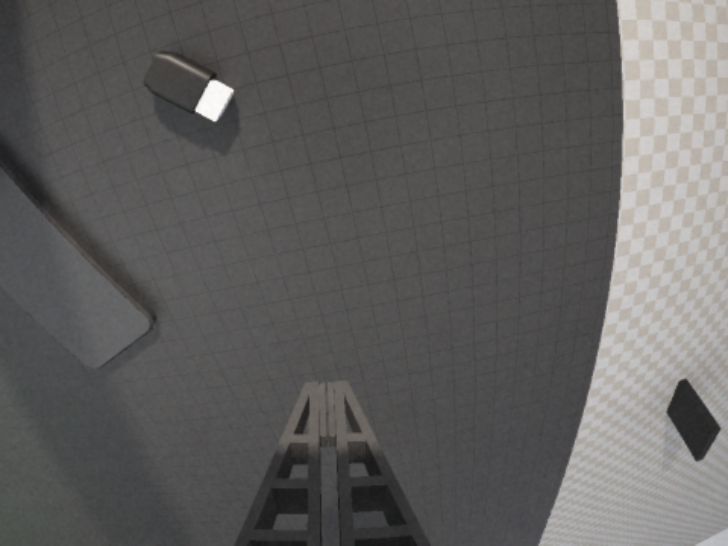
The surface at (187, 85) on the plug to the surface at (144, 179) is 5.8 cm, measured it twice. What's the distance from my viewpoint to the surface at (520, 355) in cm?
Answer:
28
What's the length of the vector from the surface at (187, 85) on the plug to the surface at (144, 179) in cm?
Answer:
5.8
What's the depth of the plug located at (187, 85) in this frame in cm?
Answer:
16.8
